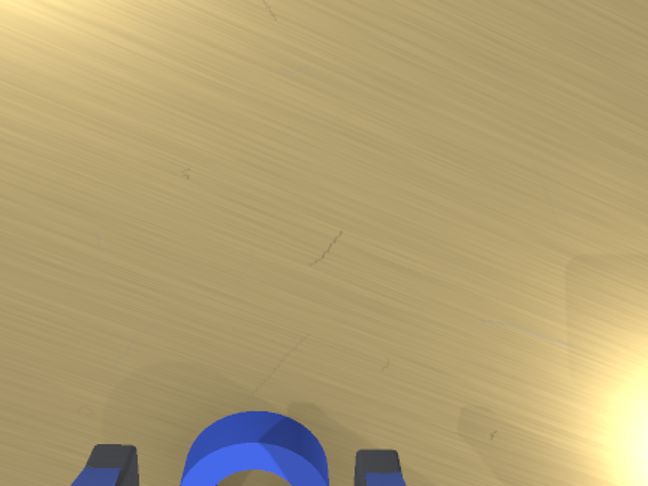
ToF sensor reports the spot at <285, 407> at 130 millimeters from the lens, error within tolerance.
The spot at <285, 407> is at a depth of 130 millimeters.
